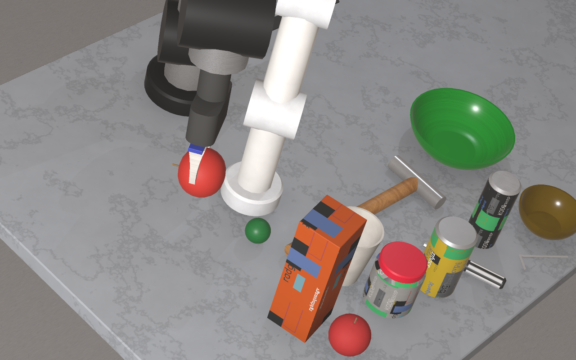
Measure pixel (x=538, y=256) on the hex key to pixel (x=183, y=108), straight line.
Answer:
roughly 0.62 metres
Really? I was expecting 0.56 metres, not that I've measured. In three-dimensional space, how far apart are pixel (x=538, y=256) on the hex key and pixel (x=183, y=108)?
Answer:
roughly 0.62 metres
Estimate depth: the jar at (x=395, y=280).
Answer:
roughly 2.04 metres
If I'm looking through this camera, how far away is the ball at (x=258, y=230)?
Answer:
roughly 2.12 metres
